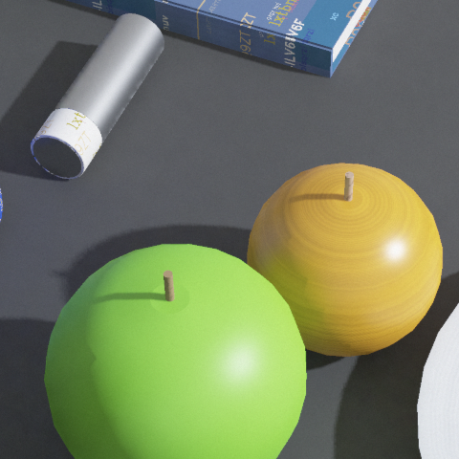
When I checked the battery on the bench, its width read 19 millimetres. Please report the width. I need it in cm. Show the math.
Physical size ≈ 1.9 cm (as stated)
So the width is 1.9 cm.
